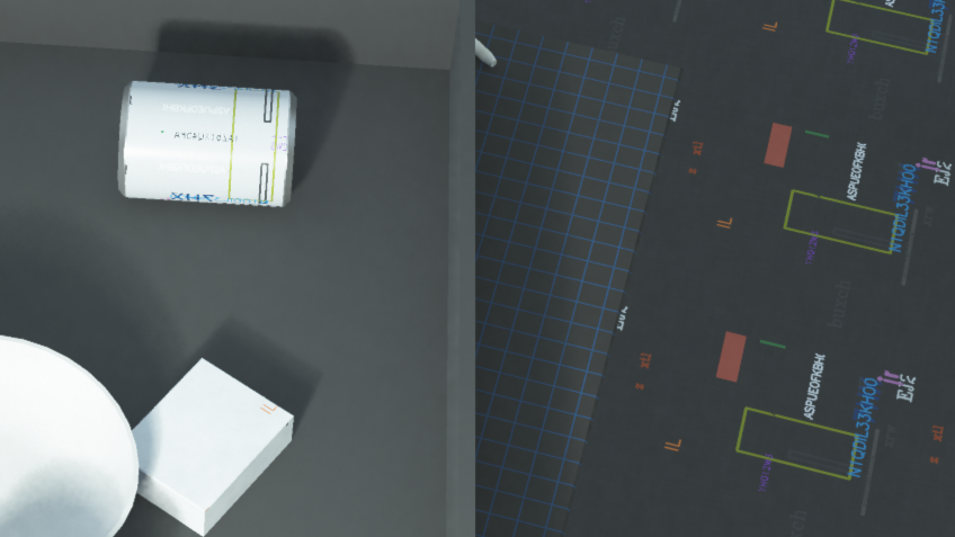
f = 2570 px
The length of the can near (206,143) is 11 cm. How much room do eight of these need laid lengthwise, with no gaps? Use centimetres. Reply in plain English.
That comes to 88 cm.
